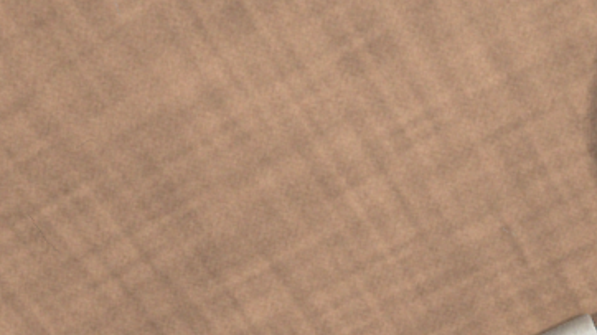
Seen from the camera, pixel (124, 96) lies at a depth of 200 mm.
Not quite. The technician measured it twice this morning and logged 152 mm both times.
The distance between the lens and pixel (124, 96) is 152 mm.
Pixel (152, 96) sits 151 mm from the camera.
